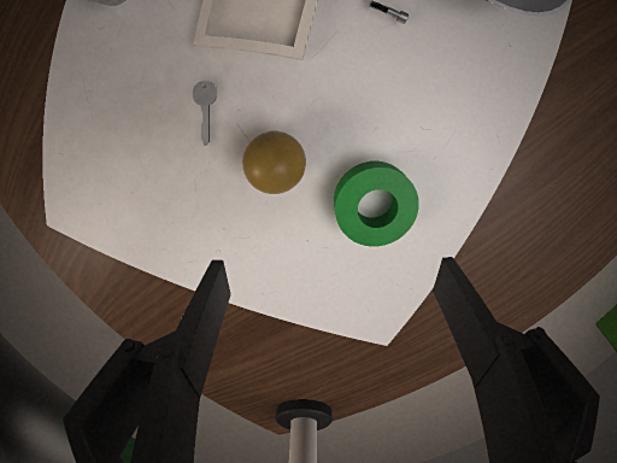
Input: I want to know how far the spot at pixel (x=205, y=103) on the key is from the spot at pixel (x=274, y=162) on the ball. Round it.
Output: 8 cm.
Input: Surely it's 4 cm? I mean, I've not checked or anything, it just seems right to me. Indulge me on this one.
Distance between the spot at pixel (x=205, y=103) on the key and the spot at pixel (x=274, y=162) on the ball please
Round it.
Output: 8 cm.
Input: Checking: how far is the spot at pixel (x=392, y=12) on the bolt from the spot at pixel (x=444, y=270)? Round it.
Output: 17 cm.
